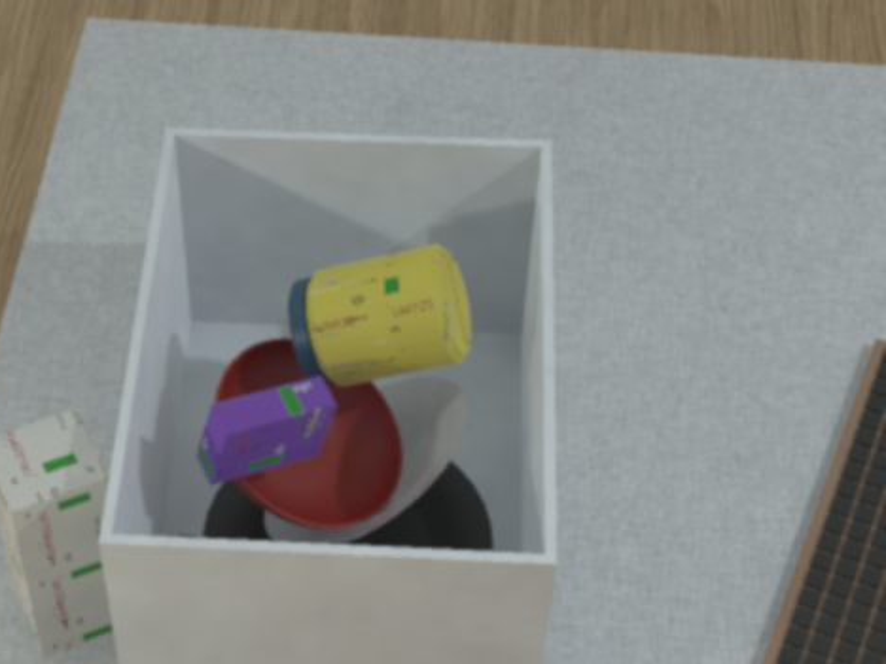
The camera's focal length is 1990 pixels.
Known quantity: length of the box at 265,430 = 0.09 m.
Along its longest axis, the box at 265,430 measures 0.09 m.
